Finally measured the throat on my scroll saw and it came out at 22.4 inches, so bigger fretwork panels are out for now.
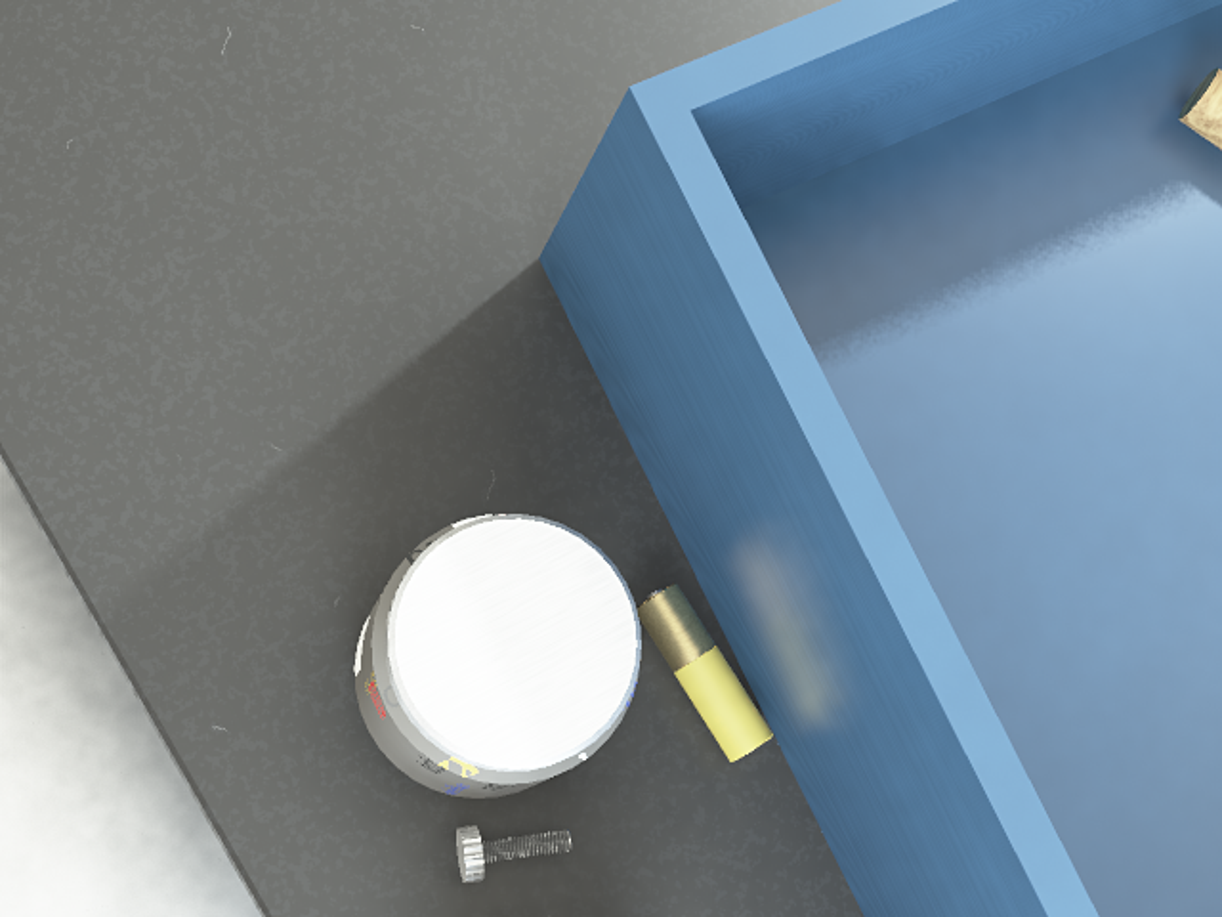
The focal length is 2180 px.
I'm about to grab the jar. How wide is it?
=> The width of the jar is 3.4 inches.
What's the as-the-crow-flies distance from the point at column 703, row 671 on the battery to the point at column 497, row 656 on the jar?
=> In the real scene, the point at column 703, row 671 on the battery and the point at column 497, row 656 on the jar are separated by 4.5 inches, point to point.
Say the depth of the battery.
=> Relative to the camera, the battery sits at a depth of 30.6 inches.
